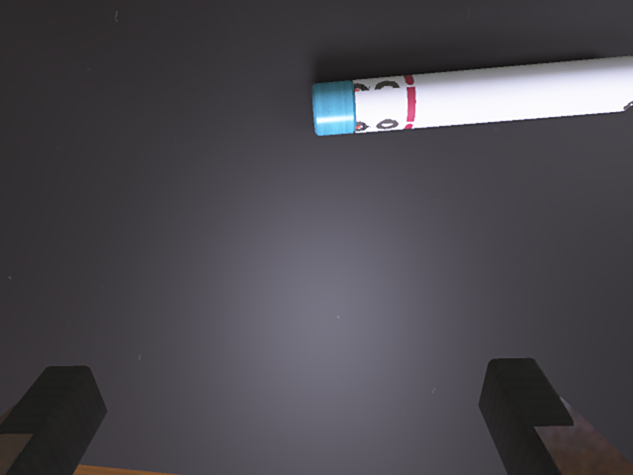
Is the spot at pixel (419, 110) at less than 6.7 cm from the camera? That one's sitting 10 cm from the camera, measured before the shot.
no
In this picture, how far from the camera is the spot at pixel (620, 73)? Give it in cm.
It's 9.6 cm away.
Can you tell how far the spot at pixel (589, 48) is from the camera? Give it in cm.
It's 10.6 cm away.
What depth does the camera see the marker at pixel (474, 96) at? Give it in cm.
That's 9.8 cm.
